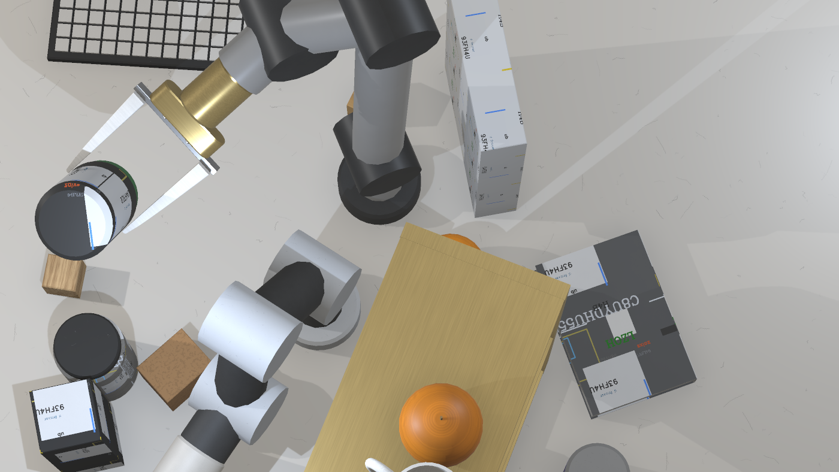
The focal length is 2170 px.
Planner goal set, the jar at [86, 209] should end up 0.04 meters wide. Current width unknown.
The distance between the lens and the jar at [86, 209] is 2.2 meters.
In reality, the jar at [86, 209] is 0.08 meters wide.
